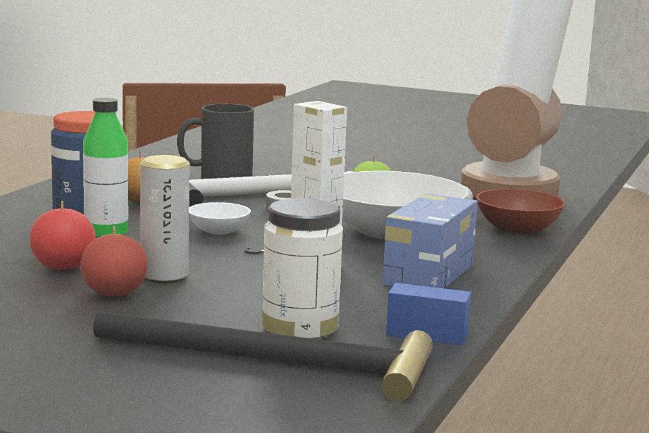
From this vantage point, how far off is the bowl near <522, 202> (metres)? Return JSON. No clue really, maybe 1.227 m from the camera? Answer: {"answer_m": 1.666}
